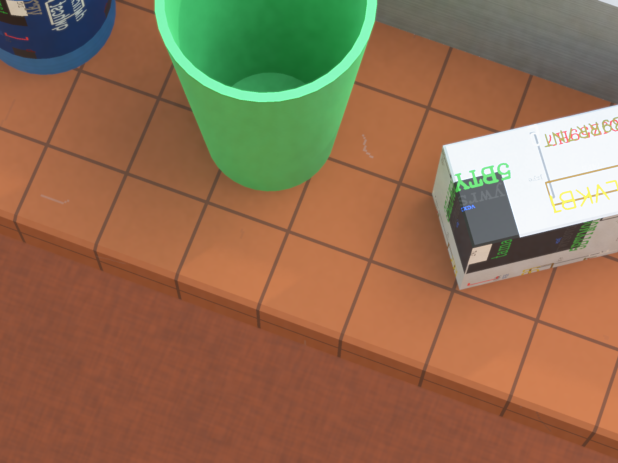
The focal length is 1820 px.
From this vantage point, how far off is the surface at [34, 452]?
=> 1512 mm
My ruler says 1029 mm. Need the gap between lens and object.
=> 1029 mm
